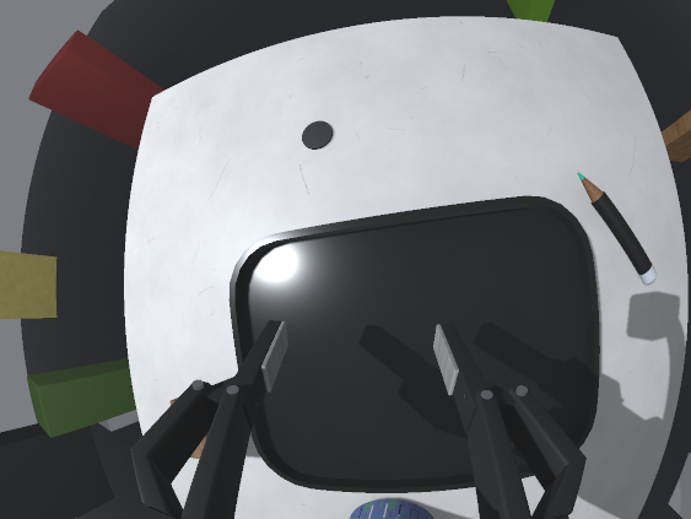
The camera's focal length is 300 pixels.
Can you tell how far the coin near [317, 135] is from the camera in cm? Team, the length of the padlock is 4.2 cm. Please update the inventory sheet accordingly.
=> about 22 cm
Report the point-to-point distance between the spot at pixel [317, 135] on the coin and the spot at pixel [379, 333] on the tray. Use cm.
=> about 16 cm
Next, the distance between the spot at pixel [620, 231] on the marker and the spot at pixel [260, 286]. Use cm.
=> about 27 cm
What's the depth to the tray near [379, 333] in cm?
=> about 19 cm
